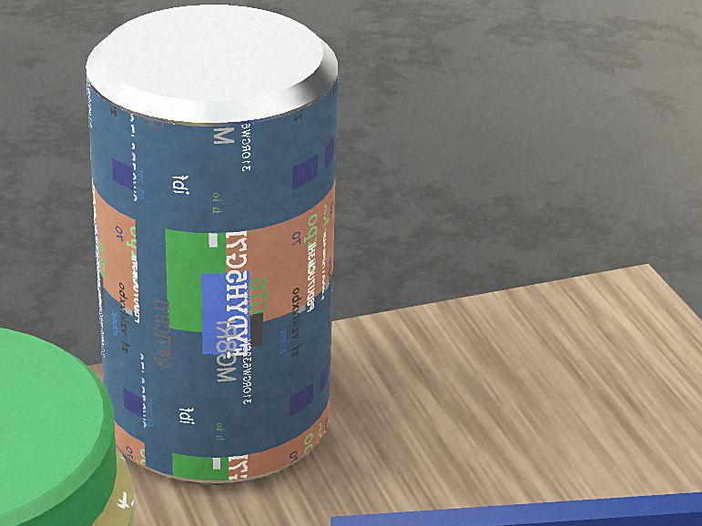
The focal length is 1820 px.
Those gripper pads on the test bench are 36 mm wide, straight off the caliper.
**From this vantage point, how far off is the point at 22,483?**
approximately 322 mm

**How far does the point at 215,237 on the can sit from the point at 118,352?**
approximately 54 mm

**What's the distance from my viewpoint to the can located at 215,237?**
approximately 469 mm

